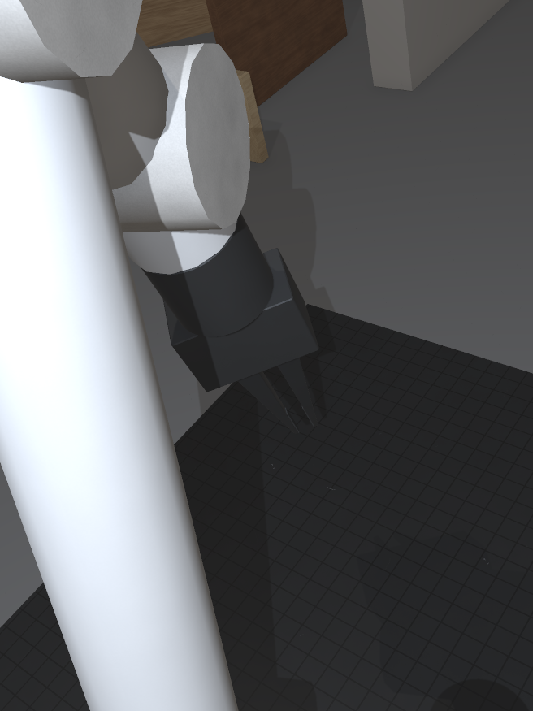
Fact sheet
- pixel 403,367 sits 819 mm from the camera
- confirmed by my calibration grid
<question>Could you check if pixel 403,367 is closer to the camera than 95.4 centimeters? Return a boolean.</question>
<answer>True</answer>
